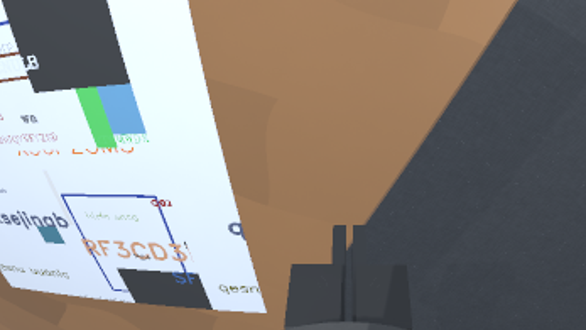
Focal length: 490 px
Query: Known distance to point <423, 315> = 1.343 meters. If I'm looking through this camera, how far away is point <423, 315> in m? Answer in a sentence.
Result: The distance from the camera to point <423, 315> is 1.343 meters.
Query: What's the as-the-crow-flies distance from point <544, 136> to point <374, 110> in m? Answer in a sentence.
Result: The straight-line distance between point <544, 136> and point <374, 110> is 0.895 meters.
